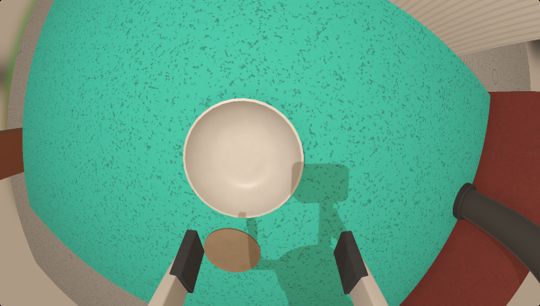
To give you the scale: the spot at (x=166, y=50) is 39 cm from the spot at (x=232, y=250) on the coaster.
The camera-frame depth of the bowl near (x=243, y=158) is 30.4 cm.
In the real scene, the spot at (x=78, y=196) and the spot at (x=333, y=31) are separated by 69.9 cm, point to point.
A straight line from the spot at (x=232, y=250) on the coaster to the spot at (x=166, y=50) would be 39 cm long.
